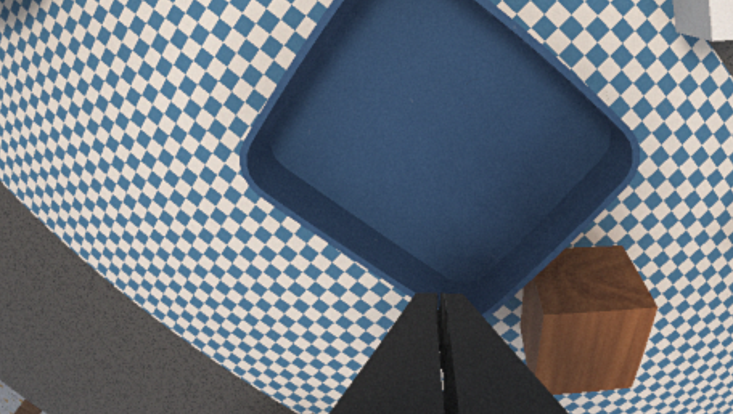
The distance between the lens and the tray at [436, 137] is 8 inches.
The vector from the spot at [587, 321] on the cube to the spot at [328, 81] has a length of 6.2 inches.
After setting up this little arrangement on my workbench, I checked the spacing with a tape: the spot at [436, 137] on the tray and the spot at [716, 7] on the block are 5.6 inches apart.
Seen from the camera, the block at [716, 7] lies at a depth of 5.3 inches.
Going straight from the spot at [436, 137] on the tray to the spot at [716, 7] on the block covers 5.6 inches.
